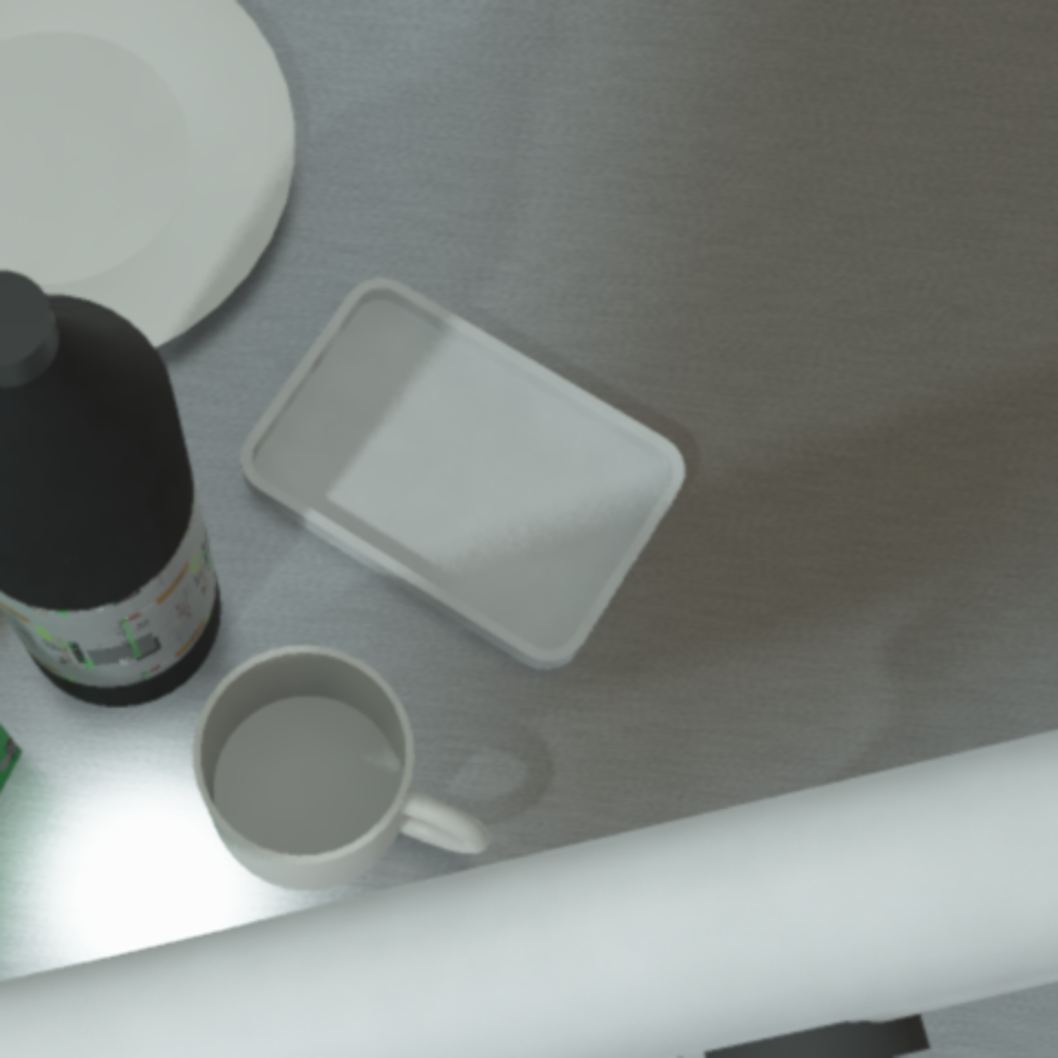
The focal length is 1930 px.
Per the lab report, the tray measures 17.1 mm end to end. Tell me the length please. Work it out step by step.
17.1 mm can't be right, so I'll go by the picture.
Distance from the camera ~ 85.1 cm
Edge pixels: (298, 367), (626, 570)
Apparent size = sqrt((626 - 298)**2 + (570 - 367)**2) = 386 px
Actual size = distance from the camera * apparent size / focal length = 85.1 * 386 / 1930 = 17.0 cm
